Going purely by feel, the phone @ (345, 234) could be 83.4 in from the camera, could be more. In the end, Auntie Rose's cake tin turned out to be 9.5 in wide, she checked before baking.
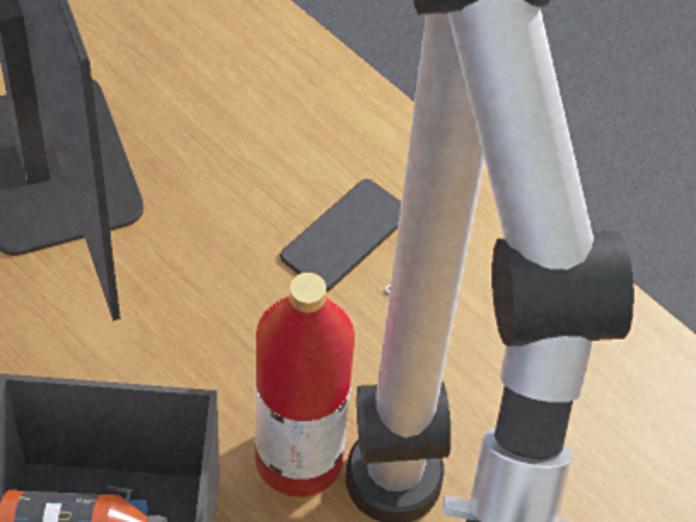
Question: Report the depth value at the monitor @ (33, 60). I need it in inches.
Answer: Roughly 65 in.

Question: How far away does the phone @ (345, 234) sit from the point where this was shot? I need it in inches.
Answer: Roughly 71.3 in.

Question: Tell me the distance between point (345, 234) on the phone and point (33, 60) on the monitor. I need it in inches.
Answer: Roughly 15.4 in.

